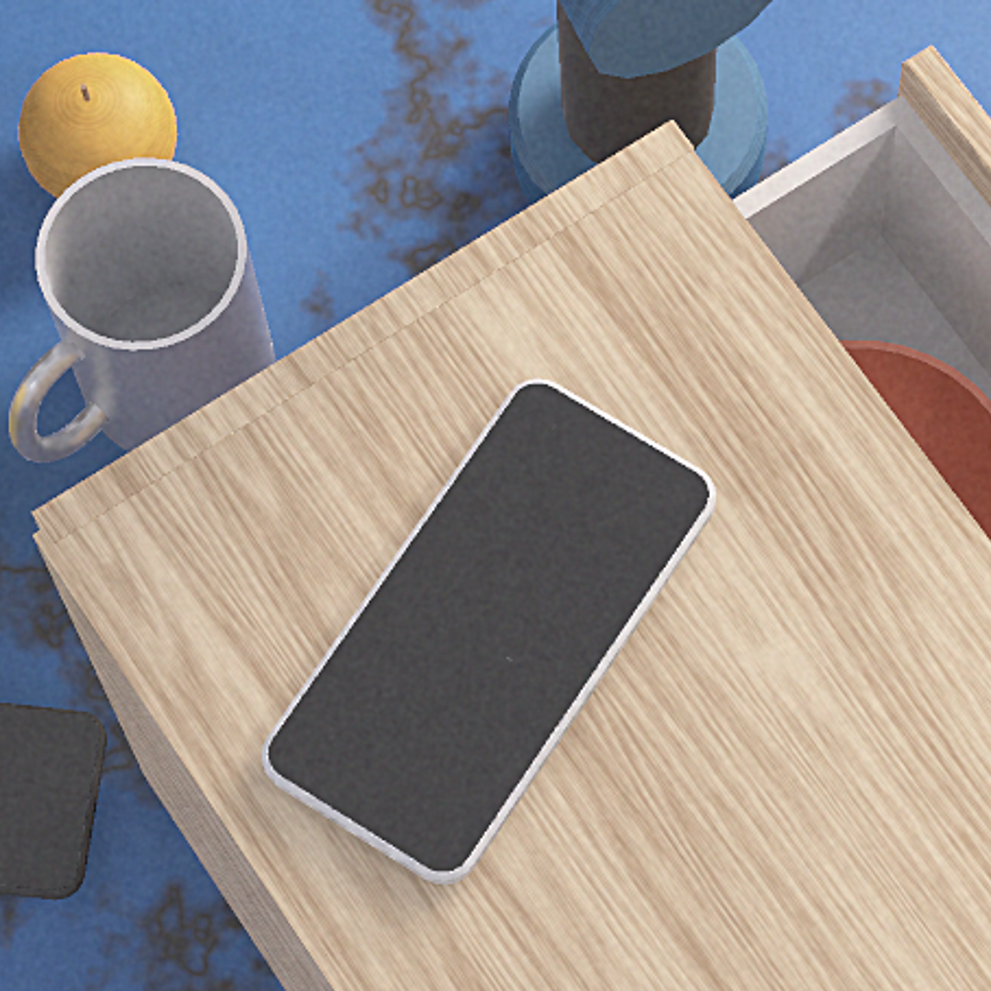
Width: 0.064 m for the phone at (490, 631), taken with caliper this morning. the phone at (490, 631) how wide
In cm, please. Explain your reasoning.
Real size = 6.4 cm, as given
No estimate is needed, so the answer is 6.4 cm.
